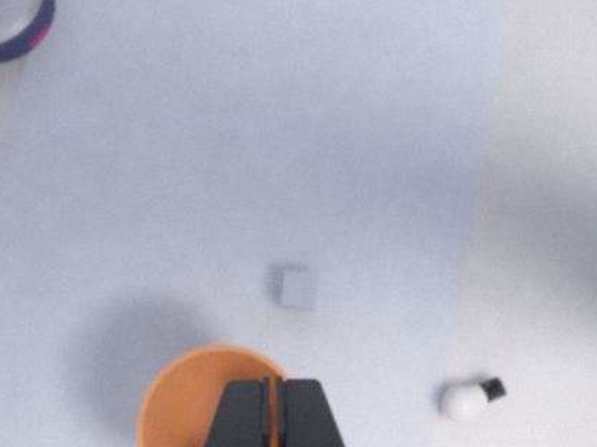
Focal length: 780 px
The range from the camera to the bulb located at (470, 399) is 47.4 centimeters.
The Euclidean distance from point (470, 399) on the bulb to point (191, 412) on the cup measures 17.4 centimeters.
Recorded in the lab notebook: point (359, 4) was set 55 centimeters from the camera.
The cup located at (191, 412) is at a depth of 48.4 centimeters.
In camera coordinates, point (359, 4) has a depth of 55 centimeters.
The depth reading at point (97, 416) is 48.5 centimeters.
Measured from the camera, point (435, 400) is 49.4 centimeters away.
